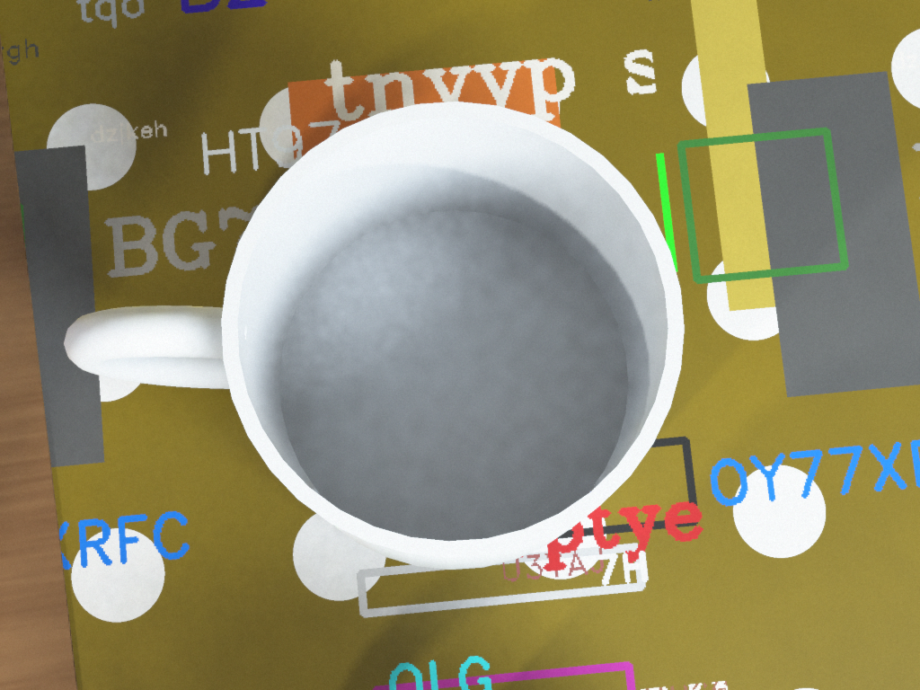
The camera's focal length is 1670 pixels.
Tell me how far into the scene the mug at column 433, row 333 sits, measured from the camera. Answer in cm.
I'd say 38.5 centimetres.
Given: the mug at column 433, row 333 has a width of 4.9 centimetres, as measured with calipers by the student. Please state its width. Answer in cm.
4.9 centimetres
